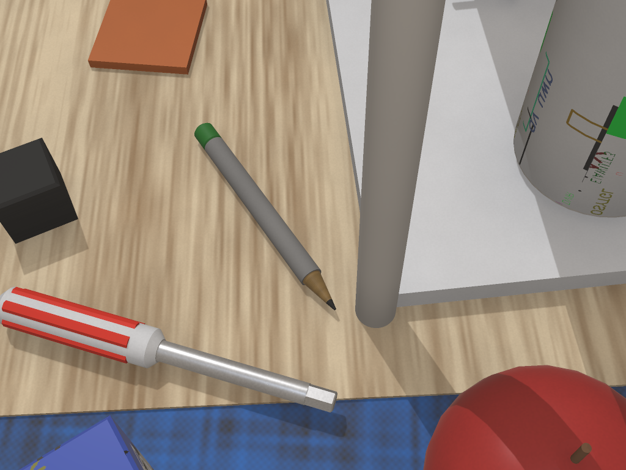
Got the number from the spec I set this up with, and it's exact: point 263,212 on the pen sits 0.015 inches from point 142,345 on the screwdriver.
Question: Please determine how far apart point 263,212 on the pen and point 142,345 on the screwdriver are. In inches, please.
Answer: I think there's been a mix-up: it looks like 2.9 inches, not 0.015 inches.

